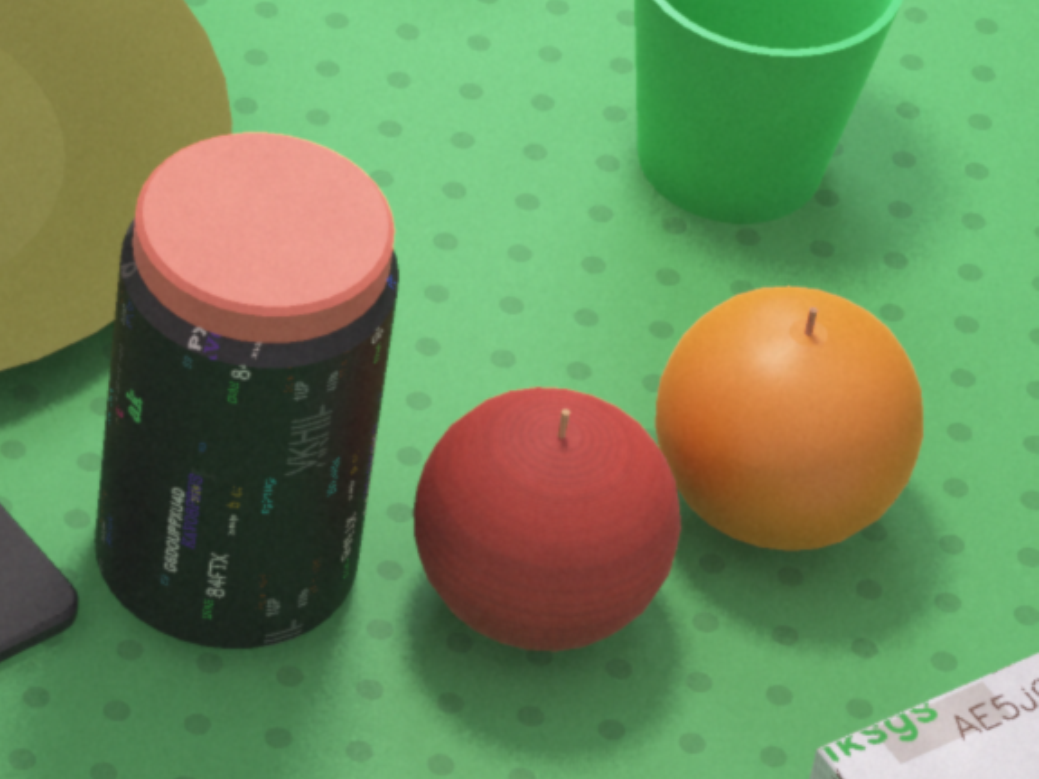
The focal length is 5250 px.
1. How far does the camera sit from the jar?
Looks like 1.52 meters.
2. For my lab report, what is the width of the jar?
About 0.08 meters across.
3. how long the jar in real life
close to 0.16 meters
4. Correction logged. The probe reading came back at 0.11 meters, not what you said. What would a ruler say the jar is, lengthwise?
0.11 meters, going by the figure you gave.
